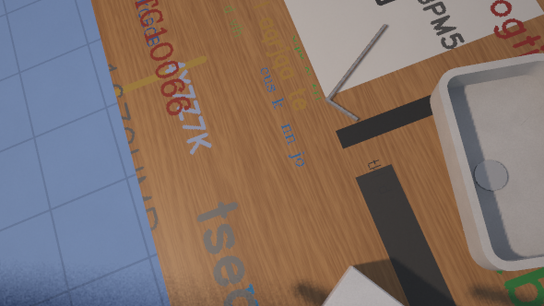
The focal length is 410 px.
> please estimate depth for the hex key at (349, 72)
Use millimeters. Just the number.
275
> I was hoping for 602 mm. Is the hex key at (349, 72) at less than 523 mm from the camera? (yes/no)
Yes.
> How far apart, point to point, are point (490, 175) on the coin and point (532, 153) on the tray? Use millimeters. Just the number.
30
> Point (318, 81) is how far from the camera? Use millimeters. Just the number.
279
